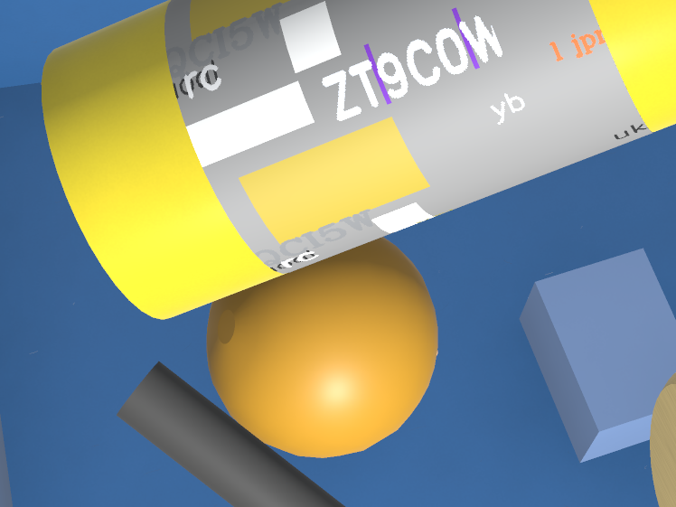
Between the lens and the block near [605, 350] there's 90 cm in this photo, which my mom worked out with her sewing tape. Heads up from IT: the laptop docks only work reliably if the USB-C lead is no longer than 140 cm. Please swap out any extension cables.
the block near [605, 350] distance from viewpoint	90 cm.
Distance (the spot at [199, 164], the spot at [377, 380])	13.2 cm.
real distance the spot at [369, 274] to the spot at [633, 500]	19.9 cm.
